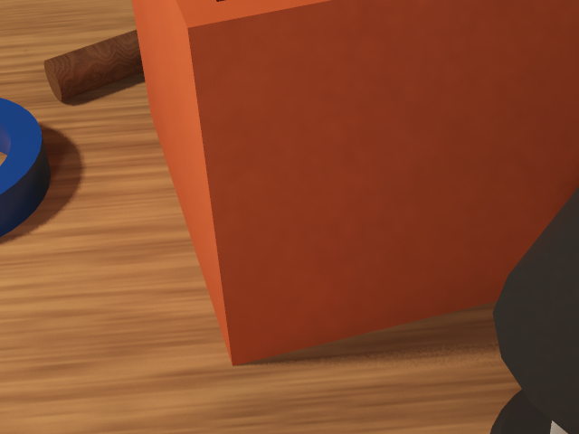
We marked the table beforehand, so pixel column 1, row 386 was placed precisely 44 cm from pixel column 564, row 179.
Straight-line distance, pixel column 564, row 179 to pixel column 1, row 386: 44 cm.
